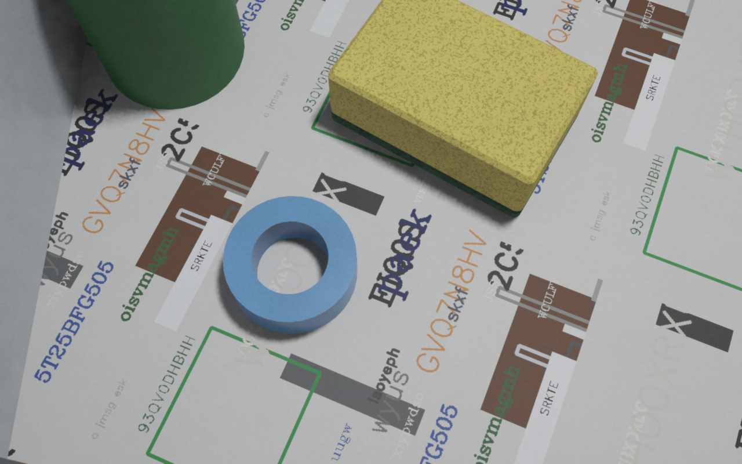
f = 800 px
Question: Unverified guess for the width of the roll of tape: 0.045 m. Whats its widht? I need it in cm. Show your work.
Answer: Distance from the camera: about 32.8 cm
Opposite edges: (232, 294), (351, 234)
Span in pixels = sqrt((351 - 232)^2 + (294 - 234)^2) = 133 px
Actual span = distance from the camera * span in pixels / focal length = 32.8 * 133 / 800 = 5.5 cm
